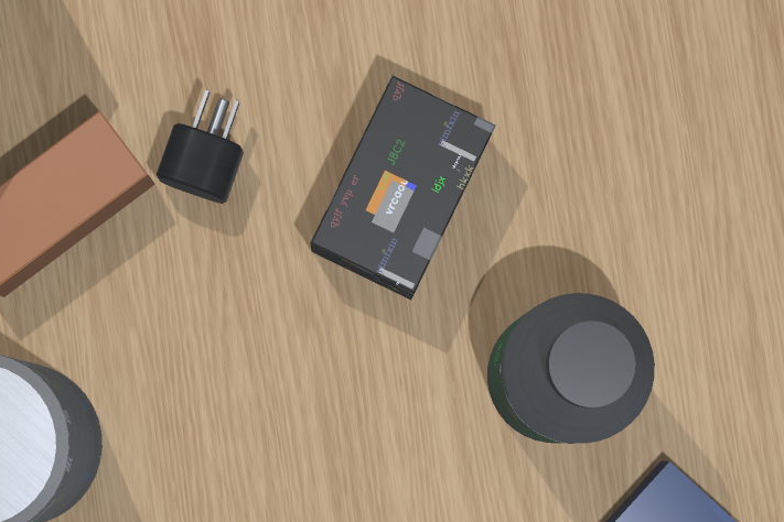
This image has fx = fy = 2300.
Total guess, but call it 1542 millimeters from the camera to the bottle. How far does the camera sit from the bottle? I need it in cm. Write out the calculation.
True size ≈ 5.4 cm
Edge pixels: (571, 294), (571, 443)
Size in pixels = 443 - 294 = 149 px
Distance from the camera = focal length × true size / size in pixels = 2300 × 5.4 / 149 = 83.4 cm
